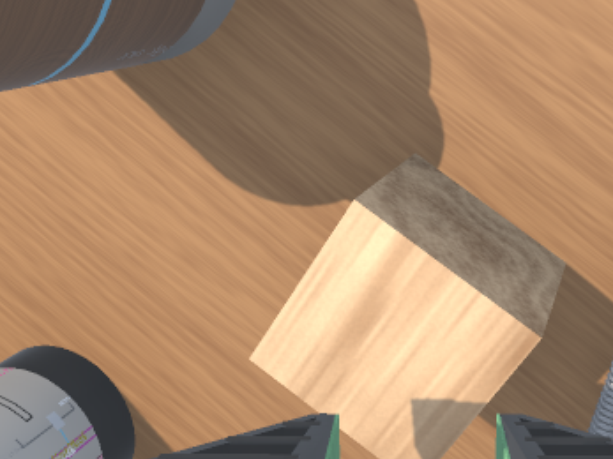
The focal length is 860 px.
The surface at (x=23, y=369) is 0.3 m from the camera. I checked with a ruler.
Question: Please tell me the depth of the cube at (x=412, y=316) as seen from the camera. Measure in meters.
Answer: 0.201 m.

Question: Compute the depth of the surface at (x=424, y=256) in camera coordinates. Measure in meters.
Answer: 0.195 m.

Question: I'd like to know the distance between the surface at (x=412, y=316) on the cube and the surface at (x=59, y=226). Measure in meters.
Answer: 0.149 m.

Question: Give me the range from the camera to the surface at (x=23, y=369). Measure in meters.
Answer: 0.3 m.

